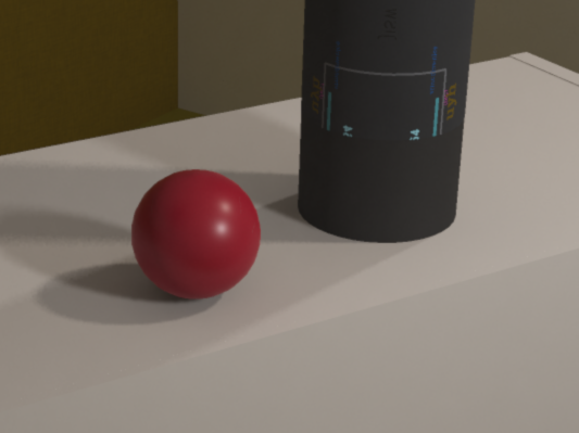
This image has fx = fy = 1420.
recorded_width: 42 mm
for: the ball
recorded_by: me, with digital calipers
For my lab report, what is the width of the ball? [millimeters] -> 42 mm
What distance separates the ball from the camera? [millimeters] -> about 454 mm
